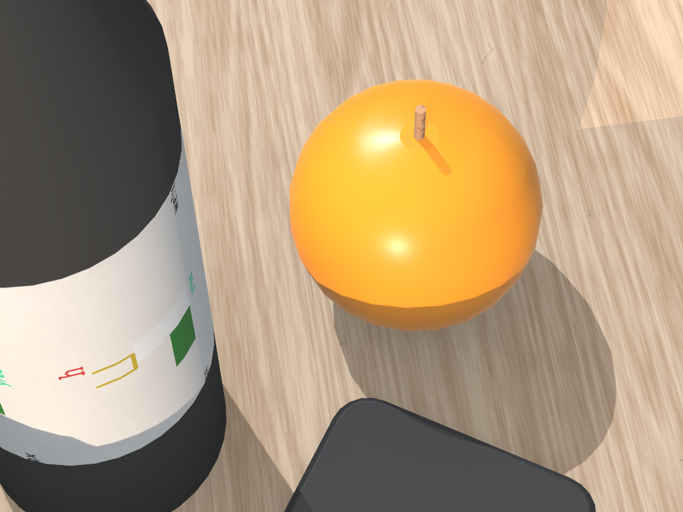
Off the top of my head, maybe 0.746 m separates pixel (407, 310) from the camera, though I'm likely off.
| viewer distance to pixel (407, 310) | 0.363 m |
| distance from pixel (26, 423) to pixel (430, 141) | 0.113 m |
